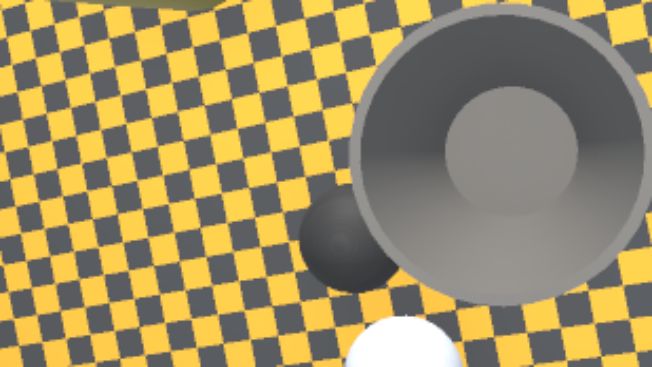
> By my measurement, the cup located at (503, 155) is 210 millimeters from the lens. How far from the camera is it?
210 millimeters
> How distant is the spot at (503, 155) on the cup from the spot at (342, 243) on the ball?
53 millimeters
